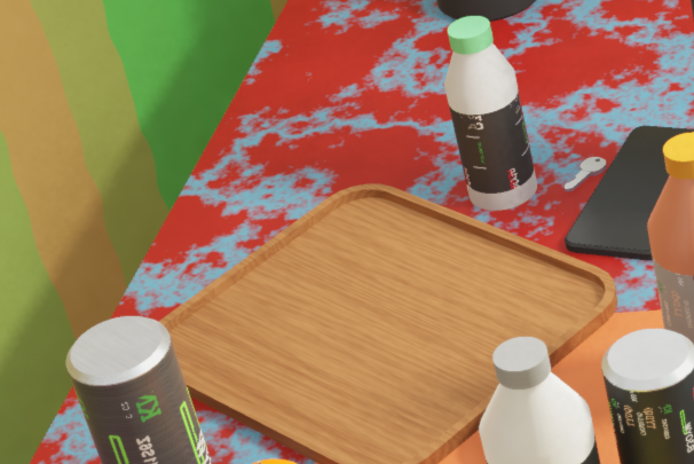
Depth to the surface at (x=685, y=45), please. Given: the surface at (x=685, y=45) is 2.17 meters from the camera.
The stated value is 2.17 meters.
